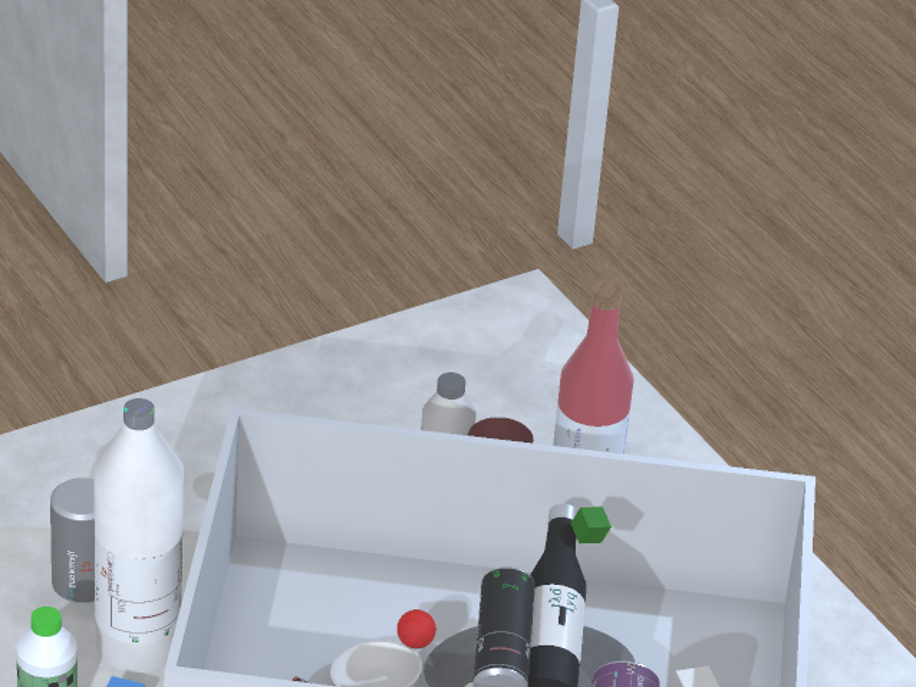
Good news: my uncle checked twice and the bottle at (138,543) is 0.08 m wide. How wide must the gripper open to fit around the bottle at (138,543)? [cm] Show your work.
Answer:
Actual span ≈ 8.0 cm (given)
So the width is 8.0 cm.
